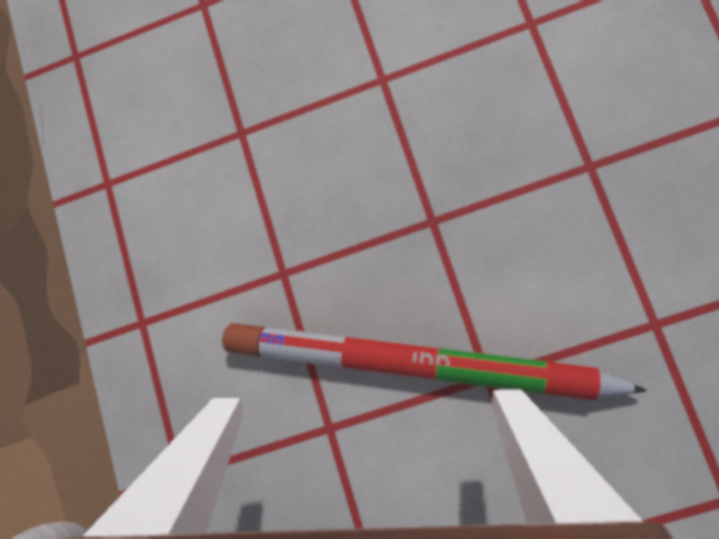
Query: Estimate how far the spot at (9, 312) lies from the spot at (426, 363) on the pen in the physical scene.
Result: Around 6.2in.
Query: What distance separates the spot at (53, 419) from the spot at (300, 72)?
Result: Around 6.1in.
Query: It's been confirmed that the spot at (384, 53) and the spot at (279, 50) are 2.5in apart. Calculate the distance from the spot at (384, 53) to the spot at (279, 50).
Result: 2.5in.
